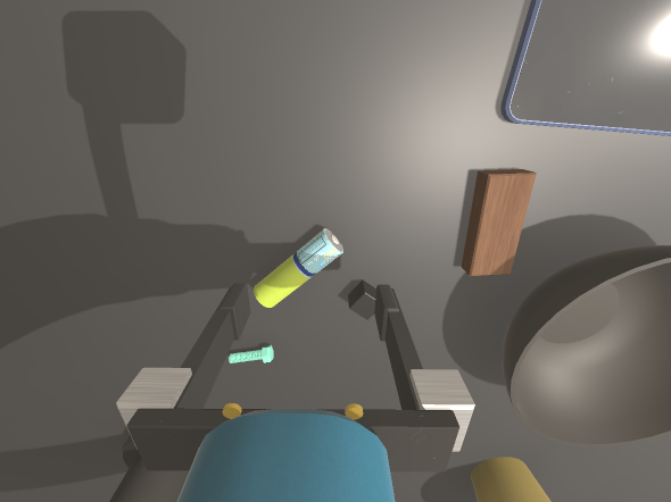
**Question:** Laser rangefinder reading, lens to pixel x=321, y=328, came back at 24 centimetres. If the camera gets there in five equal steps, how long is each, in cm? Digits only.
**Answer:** 4.8

